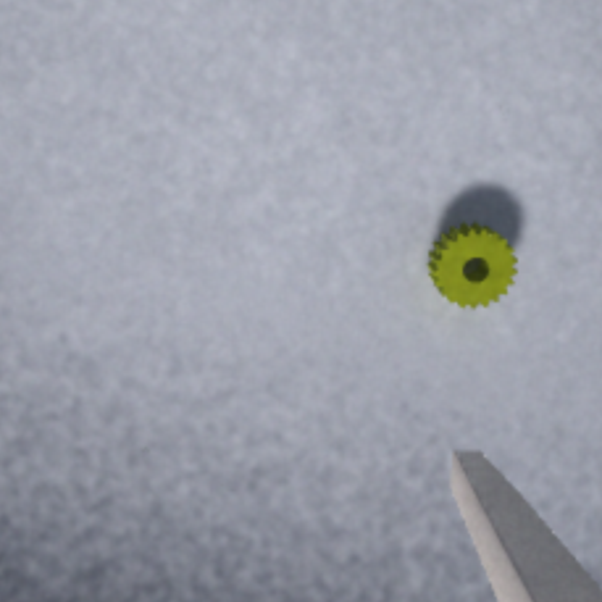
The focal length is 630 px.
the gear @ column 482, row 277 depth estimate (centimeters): 22.3
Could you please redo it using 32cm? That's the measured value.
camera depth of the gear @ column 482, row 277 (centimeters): 32
